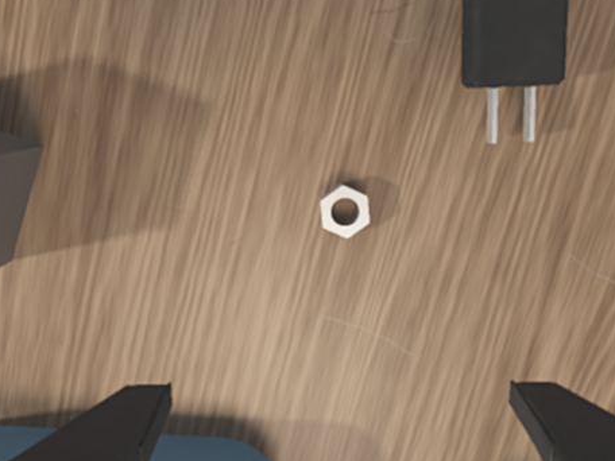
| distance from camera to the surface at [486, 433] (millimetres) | 257 |
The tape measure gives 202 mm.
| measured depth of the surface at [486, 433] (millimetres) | 202 |
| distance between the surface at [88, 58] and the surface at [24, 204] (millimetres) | 43 |
